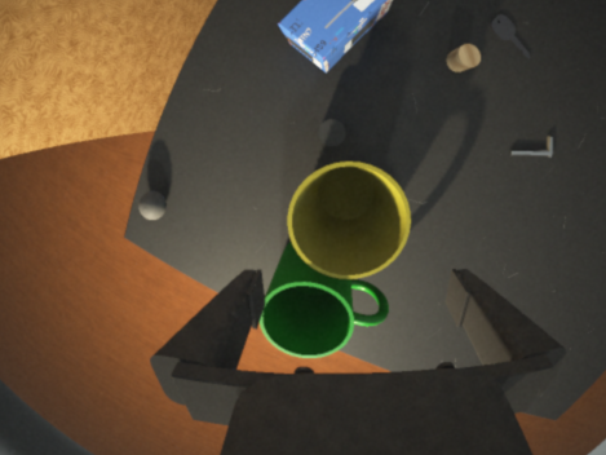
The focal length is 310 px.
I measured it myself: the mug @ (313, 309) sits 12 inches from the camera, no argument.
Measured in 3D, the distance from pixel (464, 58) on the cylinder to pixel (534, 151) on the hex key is 5 inches.
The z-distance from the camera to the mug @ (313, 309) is 12 inches.
